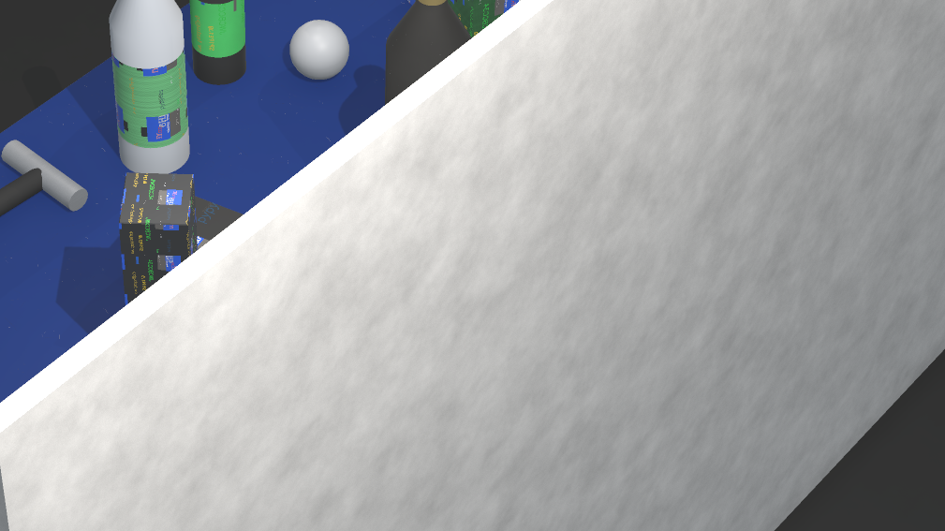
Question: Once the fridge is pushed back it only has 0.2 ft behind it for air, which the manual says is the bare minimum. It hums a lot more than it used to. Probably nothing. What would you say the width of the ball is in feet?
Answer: 0.2 ft

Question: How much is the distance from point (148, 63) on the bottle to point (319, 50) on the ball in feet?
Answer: 0.8 ft

